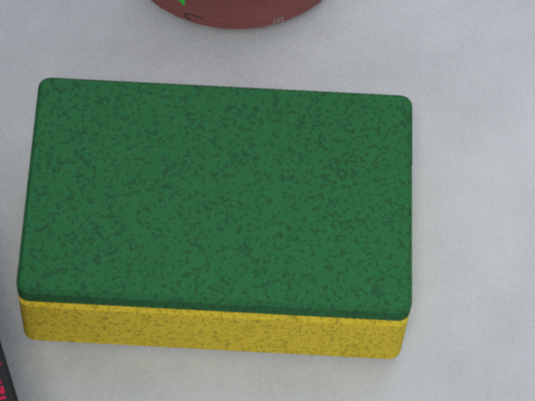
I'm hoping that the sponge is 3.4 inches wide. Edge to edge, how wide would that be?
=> My estimate is 2.6 inches.
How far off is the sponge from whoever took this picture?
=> I'd estimate 18.3 inches.
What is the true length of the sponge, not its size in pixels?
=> Roughly 3.7 inches.
